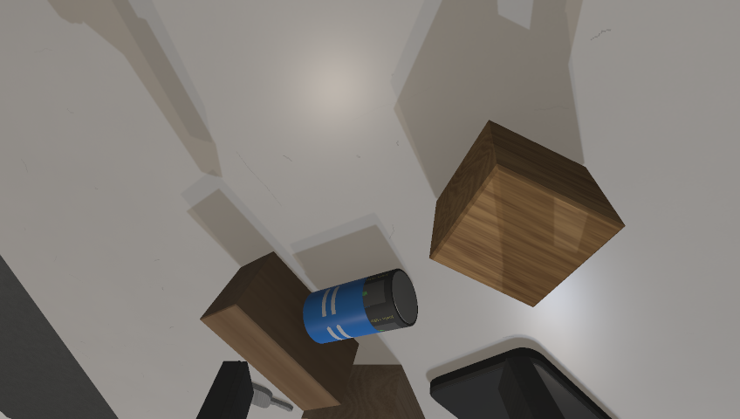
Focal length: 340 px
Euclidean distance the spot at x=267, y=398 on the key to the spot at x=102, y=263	14.9 cm
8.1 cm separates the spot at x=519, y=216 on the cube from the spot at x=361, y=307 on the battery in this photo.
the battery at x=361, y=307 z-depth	14.7 cm
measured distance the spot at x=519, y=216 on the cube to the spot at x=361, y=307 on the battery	8.1 cm
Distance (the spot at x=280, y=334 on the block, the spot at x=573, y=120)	14.4 cm
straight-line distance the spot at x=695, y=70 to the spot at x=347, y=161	10.9 cm
